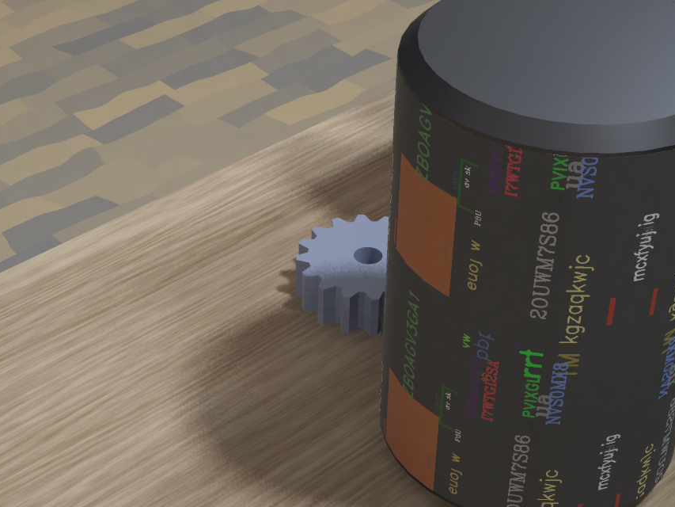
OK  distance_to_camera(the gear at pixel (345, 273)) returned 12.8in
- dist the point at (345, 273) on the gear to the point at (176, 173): 45.8in
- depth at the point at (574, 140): 9.1in
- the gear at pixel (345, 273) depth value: 12.8in
